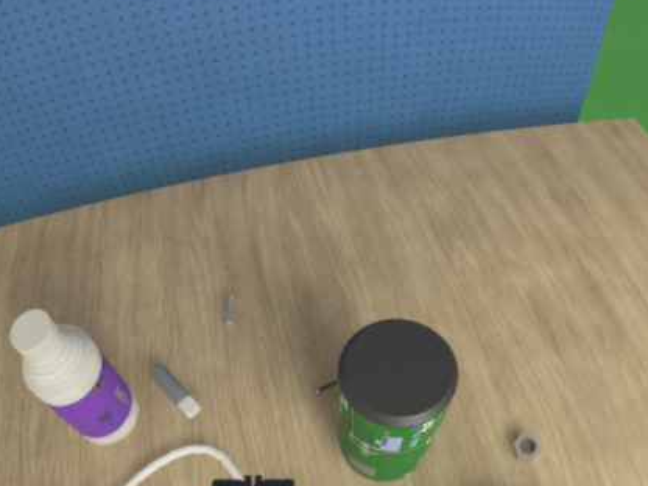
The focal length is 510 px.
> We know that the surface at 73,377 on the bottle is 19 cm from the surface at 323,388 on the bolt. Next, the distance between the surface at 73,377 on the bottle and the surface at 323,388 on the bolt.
19 cm
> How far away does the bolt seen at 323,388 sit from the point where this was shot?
About 39.4 cm
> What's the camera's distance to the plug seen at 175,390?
About 38.6 cm
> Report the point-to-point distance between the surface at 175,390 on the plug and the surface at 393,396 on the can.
About 20.2 cm
